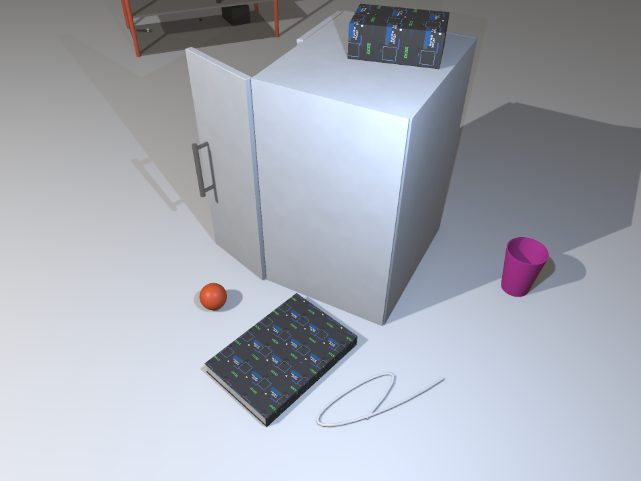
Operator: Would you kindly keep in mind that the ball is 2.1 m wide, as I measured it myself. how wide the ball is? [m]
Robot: Roughly 0.054 m. The 2.1 m figure must have the wrong number or unit.
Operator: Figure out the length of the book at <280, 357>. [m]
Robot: It's about 0.247 m long.
